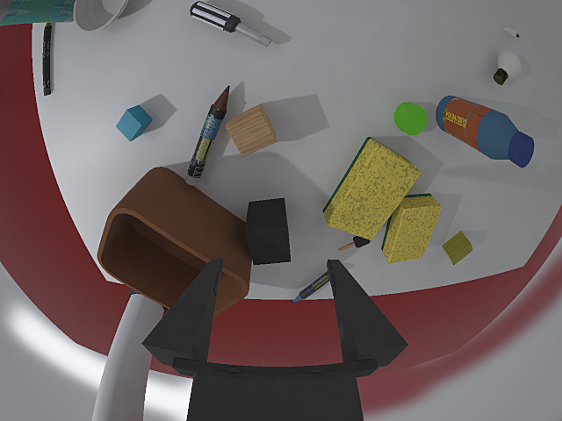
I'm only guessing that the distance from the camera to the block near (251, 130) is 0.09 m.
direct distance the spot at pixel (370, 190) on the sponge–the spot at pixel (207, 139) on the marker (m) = 0.18
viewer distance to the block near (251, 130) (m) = 0.19
